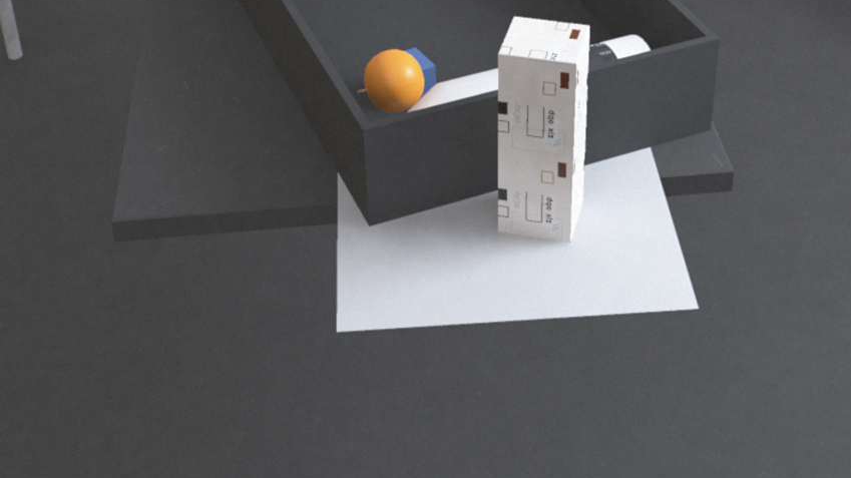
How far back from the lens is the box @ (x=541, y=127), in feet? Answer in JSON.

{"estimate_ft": 4.5}

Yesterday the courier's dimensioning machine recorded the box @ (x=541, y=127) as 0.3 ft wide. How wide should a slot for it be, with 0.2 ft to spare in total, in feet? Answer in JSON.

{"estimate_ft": 0.5}

